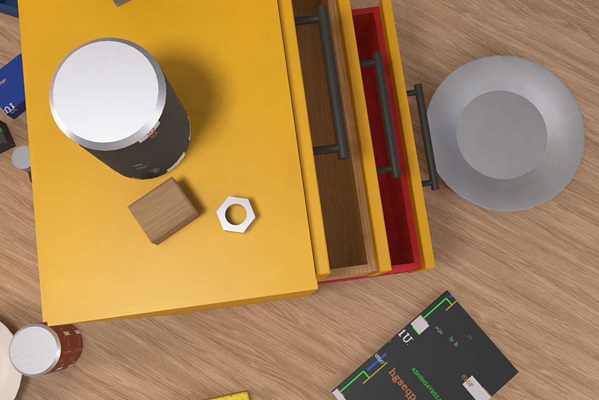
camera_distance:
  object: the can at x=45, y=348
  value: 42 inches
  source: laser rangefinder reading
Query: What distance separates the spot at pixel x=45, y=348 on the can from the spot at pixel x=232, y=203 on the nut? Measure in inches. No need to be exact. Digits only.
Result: 25
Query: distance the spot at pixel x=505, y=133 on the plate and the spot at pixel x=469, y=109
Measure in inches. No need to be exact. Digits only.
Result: 3
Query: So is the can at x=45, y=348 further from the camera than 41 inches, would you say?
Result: Yes.
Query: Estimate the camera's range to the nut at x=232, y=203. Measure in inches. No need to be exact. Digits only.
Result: 22
